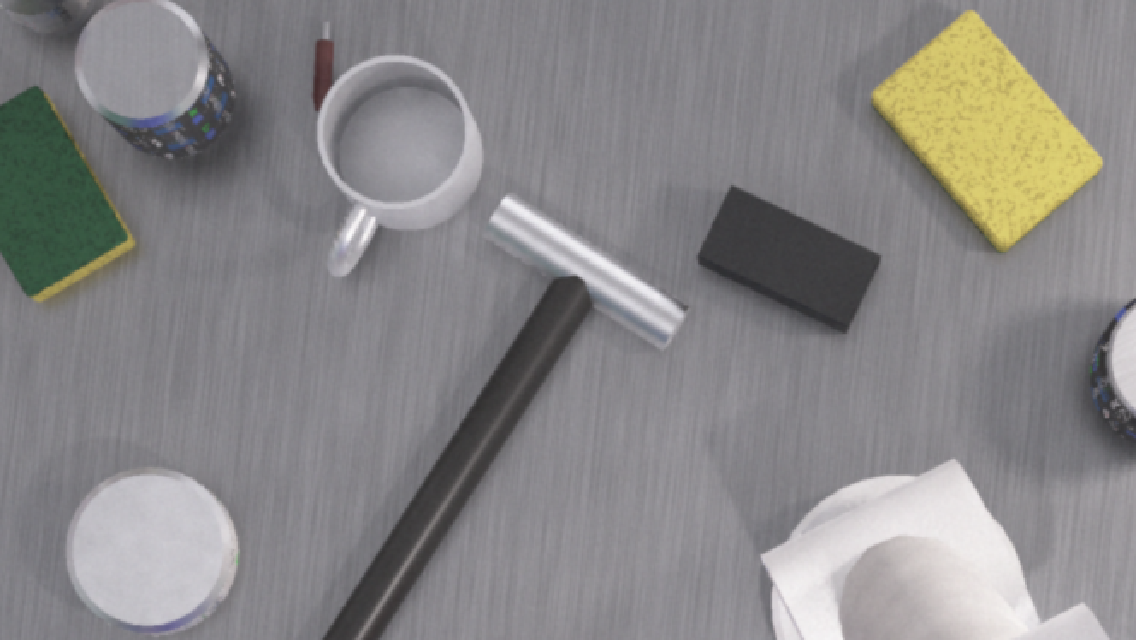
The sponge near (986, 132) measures 0.2 feet across.
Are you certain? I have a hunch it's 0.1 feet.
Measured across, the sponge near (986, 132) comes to 0.2 feet.
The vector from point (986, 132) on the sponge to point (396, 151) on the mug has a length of 1 foot.
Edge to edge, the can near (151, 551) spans 0.3 feet.
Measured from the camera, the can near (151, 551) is 7.9 feet away.
